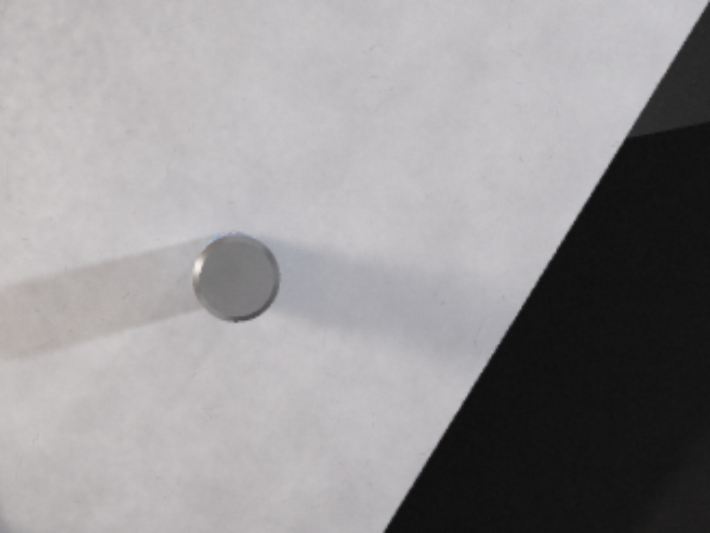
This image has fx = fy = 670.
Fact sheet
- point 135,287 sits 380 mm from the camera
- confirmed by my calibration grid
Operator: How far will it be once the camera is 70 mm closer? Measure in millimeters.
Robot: 310 mm.
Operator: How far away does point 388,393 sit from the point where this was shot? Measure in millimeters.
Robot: Approx. 414 mm.
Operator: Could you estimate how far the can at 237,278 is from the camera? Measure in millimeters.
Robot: Approx. 294 mm.
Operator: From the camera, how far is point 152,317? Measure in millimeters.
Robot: Approx. 383 mm.
